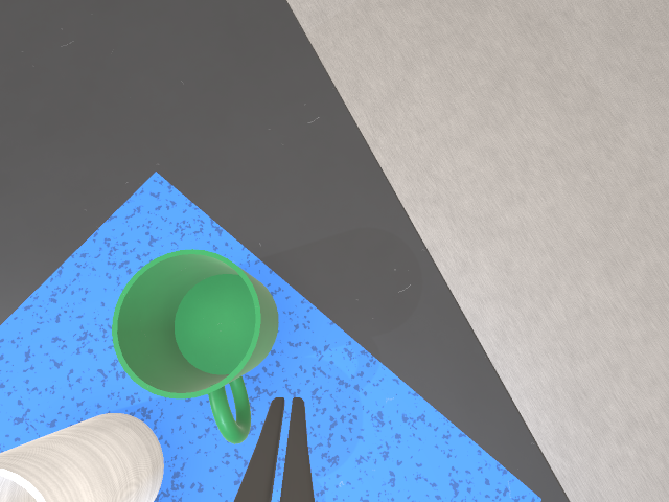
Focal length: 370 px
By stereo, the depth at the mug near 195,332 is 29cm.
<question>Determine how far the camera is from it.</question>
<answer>29cm</answer>
